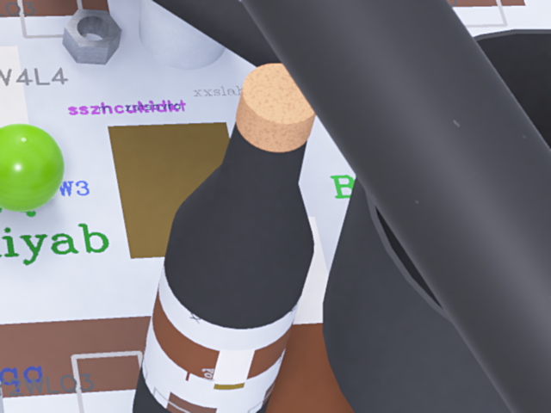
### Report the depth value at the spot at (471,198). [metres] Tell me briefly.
Close to 0.547 meters.

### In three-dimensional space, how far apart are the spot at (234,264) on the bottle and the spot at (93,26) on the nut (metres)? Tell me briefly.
Roughly 0.297 meters.

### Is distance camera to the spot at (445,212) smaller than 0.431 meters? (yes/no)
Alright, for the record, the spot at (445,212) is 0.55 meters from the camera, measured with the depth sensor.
no

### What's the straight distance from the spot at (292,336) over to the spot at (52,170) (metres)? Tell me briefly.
It comes to 0.139 meters.

